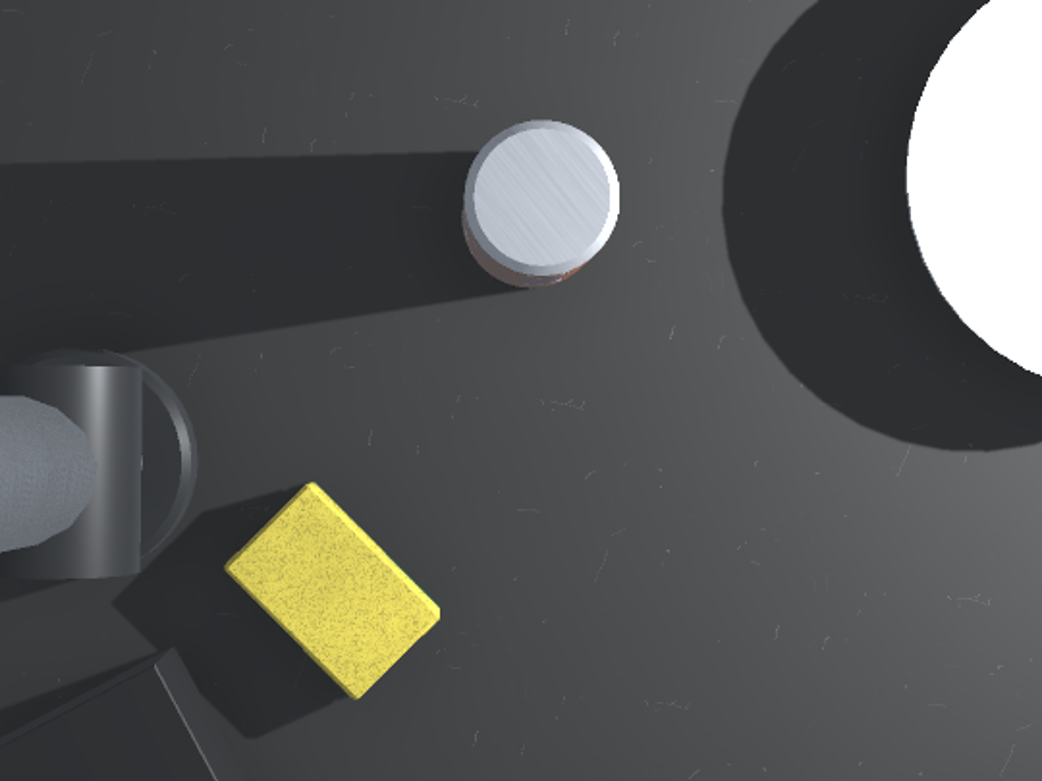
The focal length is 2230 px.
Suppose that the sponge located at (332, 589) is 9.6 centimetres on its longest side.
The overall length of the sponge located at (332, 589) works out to 9.6 centimetres.
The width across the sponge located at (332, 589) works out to 6.4 centimetres.
